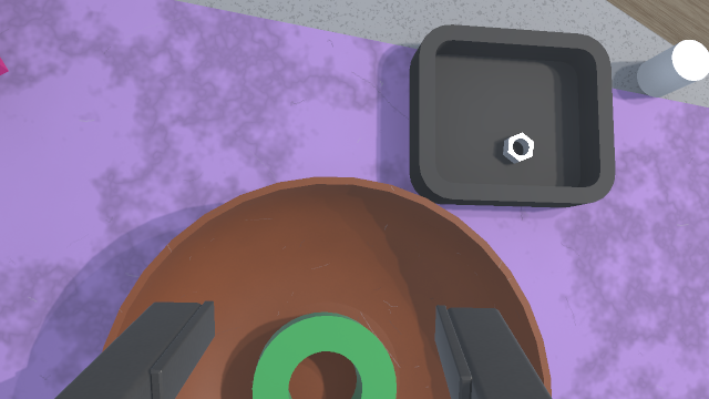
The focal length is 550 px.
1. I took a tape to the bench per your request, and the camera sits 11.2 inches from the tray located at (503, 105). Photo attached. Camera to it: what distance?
It's 11.2 inches away.
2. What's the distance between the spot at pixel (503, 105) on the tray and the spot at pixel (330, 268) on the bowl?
I get 4.8 inches.
